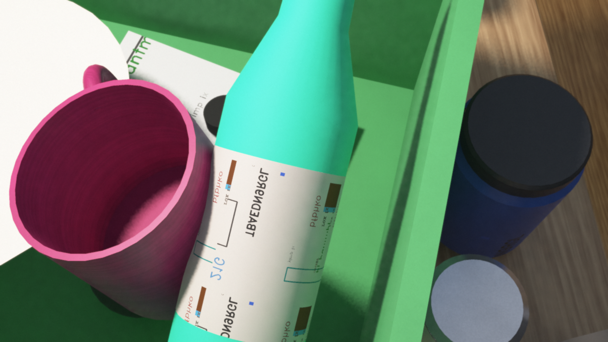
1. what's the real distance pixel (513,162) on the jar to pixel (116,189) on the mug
roughly 0.21 metres
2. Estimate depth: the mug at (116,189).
roughly 0.4 metres
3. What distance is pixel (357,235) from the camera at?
roughly 0.52 metres
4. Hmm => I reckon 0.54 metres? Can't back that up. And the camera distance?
roughly 0.52 metres
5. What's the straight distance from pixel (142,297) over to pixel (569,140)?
roughly 0.24 metres
